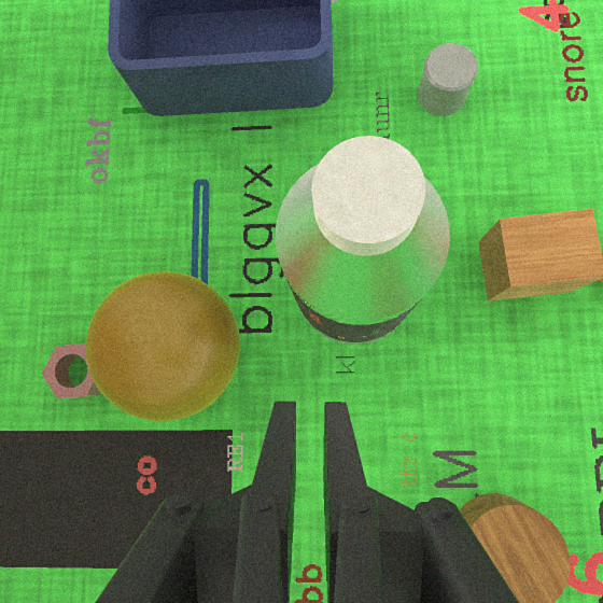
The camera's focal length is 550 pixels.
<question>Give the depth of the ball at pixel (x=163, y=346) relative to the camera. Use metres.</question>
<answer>Roughly 0.213 meters.</answer>
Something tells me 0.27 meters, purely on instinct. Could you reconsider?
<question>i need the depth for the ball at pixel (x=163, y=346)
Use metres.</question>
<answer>Approximately 0.213 meters.</answer>
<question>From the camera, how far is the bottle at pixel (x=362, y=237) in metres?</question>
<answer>That's 0.143 meters.</answer>
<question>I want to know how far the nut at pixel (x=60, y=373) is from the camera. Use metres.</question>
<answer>I'd estimate 0.273 meters.</answer>
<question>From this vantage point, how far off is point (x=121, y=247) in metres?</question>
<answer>I'd say 0.29 meters.</answer>
